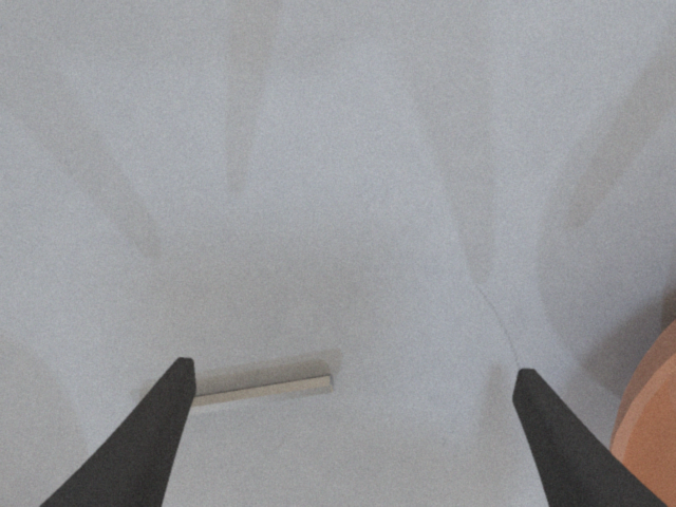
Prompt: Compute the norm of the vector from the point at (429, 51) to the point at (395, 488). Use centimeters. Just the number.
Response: 12.8

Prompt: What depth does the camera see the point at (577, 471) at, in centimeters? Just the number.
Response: 10

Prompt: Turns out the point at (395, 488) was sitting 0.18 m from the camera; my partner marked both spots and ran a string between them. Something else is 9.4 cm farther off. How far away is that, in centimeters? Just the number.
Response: 27.4

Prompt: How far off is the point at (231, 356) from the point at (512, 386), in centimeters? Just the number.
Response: 7.7

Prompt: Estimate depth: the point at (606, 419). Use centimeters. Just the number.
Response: 16.3

